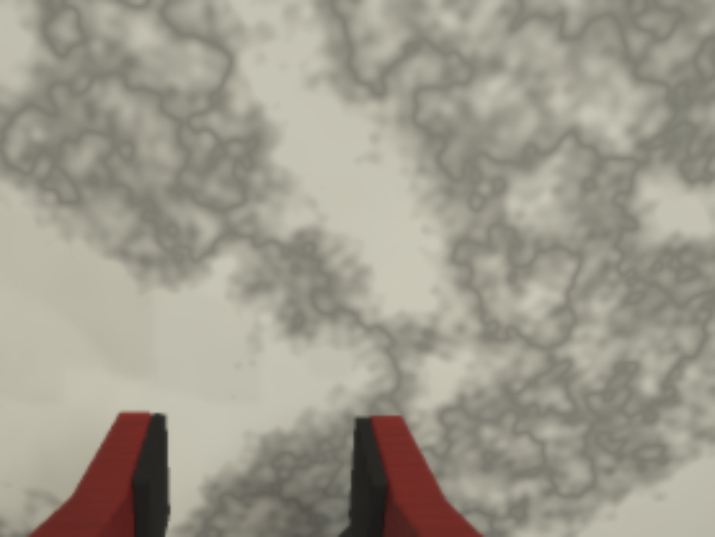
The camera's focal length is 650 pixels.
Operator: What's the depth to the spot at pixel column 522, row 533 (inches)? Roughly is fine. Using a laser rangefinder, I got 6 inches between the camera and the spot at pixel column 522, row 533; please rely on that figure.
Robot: 6 inches
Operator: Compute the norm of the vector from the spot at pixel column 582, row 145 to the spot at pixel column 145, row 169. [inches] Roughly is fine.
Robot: about 3 inches
